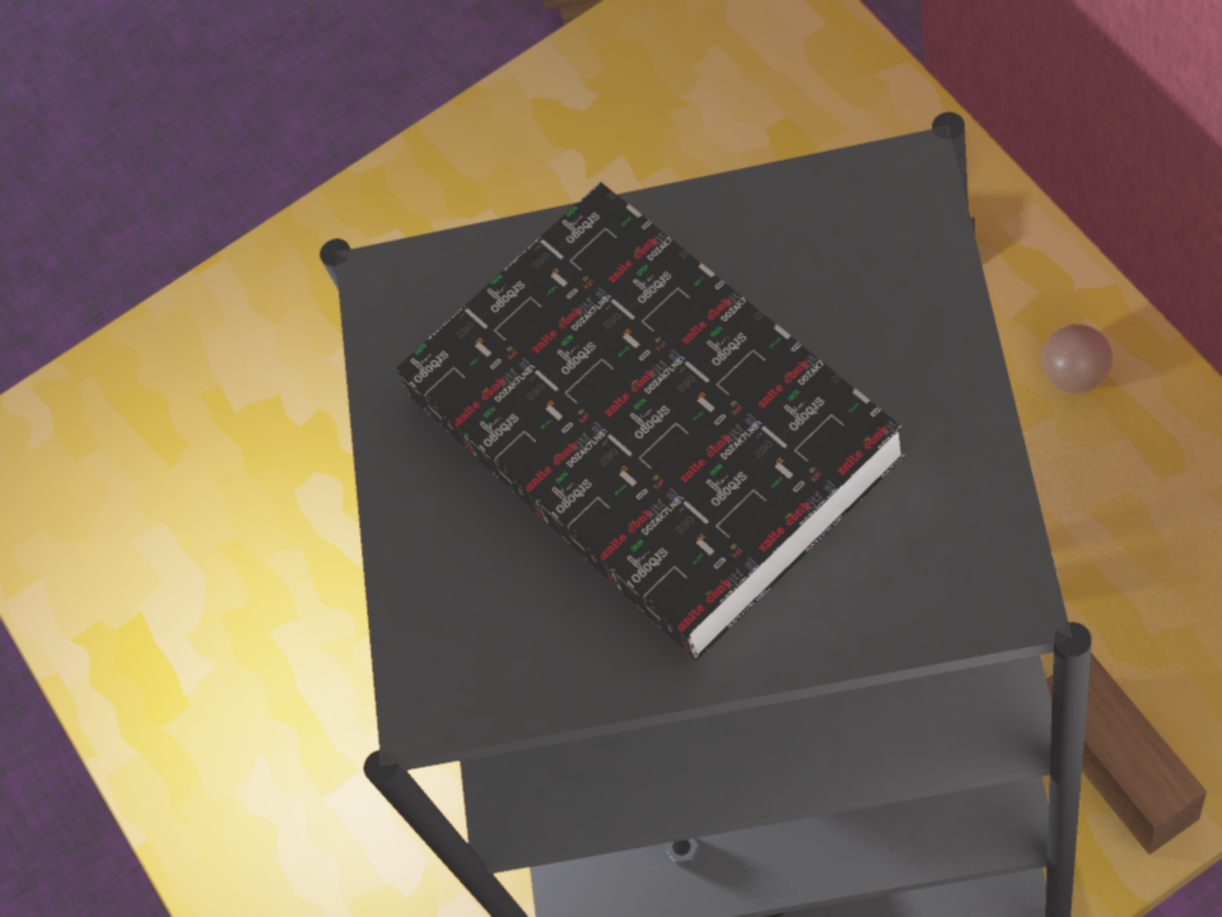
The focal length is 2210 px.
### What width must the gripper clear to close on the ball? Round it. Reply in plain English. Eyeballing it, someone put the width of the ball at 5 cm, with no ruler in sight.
6 cm

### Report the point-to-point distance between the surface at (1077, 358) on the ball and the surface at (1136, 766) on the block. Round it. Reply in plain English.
About 35 cm apart.

